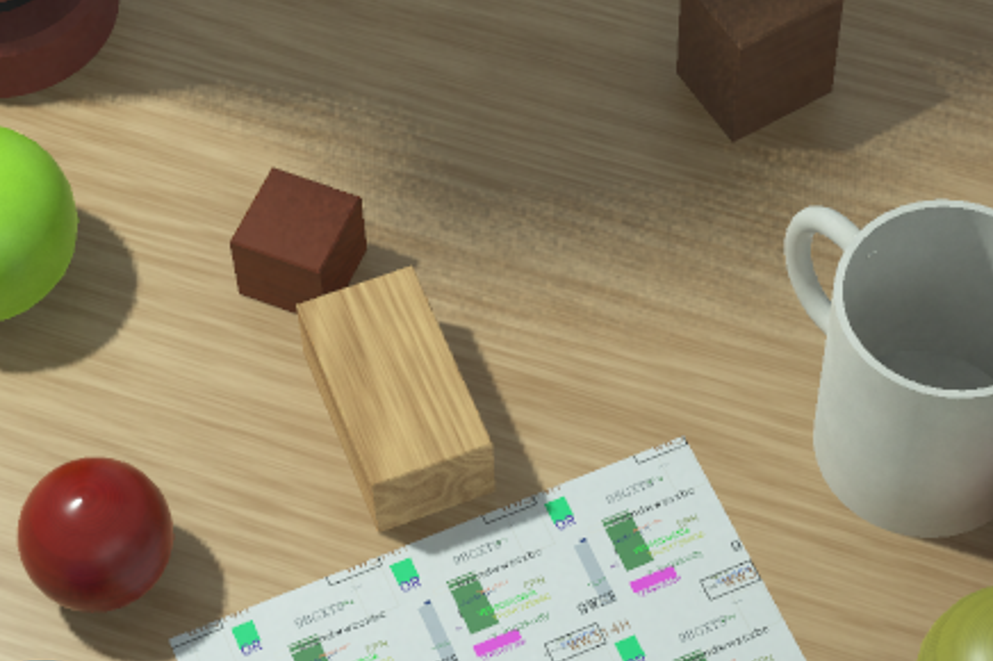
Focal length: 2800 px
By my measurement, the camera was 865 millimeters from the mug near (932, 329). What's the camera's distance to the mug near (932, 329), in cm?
86.5 cm
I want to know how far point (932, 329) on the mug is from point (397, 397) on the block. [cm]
16.7 cm
